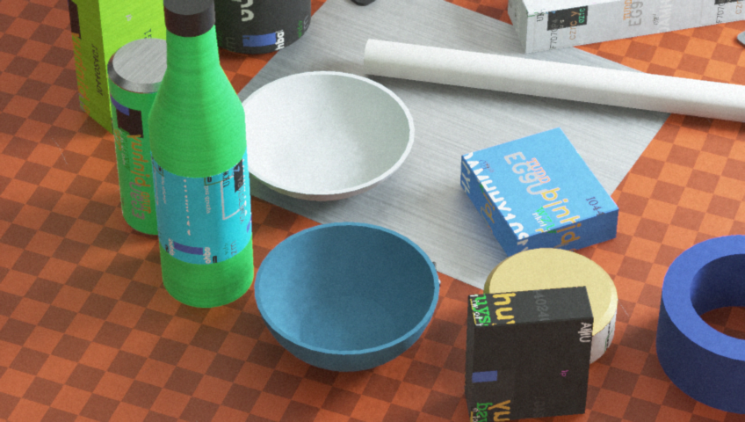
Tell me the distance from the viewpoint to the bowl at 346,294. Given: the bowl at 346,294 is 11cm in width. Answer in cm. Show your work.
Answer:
True size = 11.0 cm (given)
Edges: (255, 296), (437, 296)
Size in the image = 437 - 255 = 182 px
Focal length ≈ 2300 px
Depth = focal length * true size / size in the image = 2300 * 11.0 / 182 = 139.0 cm
